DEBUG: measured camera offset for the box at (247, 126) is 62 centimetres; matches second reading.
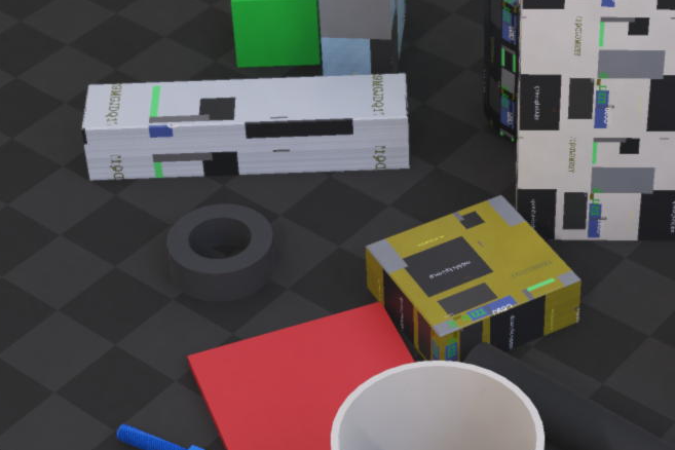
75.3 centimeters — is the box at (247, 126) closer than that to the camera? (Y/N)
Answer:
Y.
